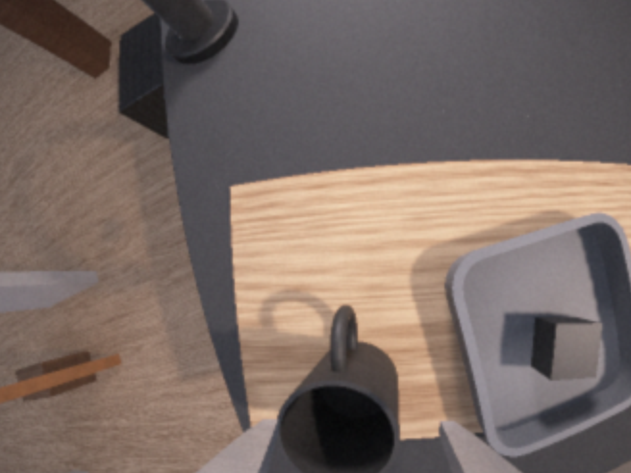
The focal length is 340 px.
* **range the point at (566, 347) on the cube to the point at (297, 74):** 34.2 centimetres.
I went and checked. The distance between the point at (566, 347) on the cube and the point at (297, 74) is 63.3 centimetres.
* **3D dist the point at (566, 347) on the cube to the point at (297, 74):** 63.3 centimetres.
